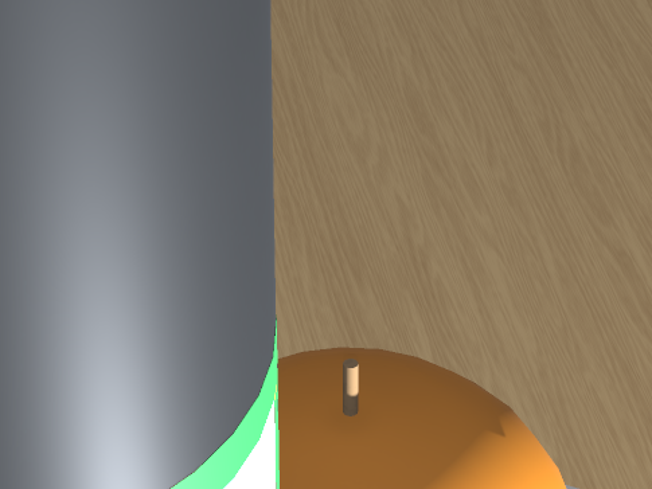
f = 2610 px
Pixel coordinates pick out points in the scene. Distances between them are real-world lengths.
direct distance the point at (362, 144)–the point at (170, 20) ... 2552 millimetres
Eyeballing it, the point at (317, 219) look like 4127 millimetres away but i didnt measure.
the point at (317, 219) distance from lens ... 2701 millimetres
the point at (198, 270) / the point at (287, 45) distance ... 2704 millimetres
